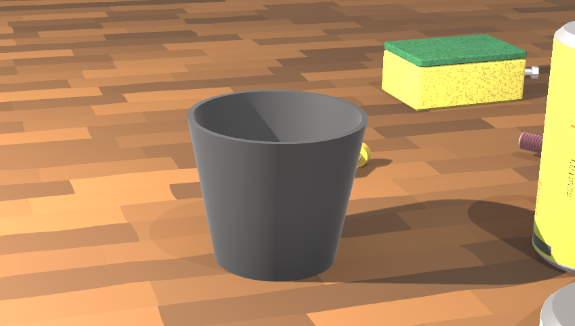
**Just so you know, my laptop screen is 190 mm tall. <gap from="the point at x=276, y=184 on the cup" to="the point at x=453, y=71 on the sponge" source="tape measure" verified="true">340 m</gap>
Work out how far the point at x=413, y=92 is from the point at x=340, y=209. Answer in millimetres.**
296 mm.

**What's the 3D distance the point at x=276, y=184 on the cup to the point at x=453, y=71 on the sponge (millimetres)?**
I think there's been a mix-up: it looks like 342 mm, not 340 m.

